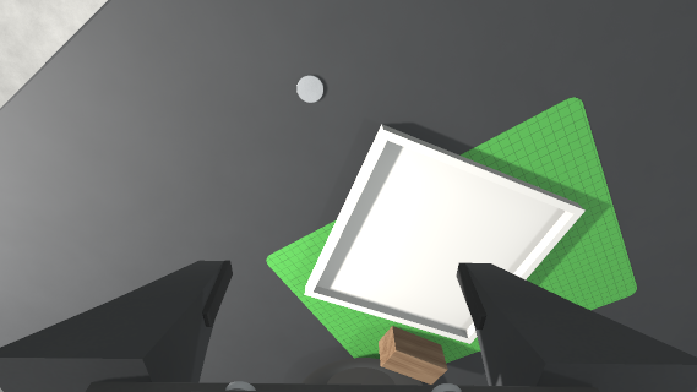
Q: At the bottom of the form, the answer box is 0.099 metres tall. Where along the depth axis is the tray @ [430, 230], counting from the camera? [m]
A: Its depth is about 0.364 m.
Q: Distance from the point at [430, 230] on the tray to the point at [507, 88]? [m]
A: Estimated: 0.143 m.
